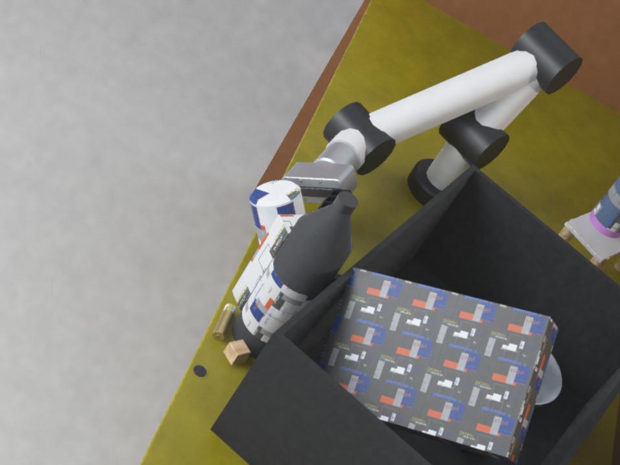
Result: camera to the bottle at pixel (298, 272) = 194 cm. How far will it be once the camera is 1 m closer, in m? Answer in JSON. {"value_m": 0.94}
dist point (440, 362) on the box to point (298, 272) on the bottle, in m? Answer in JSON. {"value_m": 0.24}
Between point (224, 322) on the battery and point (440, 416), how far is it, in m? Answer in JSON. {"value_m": 0.39}
